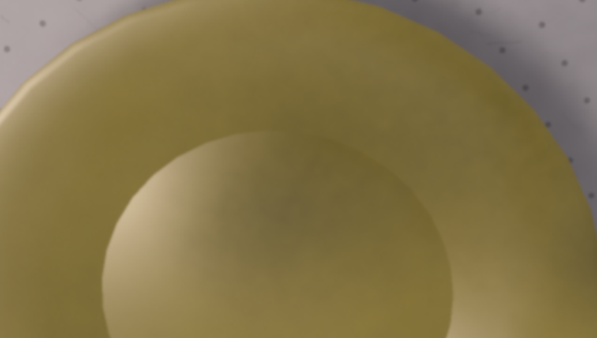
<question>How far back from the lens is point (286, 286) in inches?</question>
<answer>Its depth is about 8.2 in.</answer>
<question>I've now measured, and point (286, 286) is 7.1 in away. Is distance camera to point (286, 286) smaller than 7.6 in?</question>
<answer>Yes</answer>
